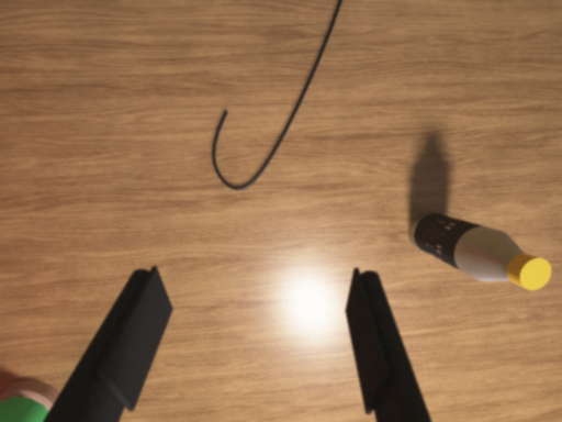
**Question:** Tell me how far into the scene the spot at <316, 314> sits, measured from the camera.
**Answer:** About 404 mm.

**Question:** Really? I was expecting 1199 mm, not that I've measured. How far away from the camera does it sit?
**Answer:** 404 mm, roughly.

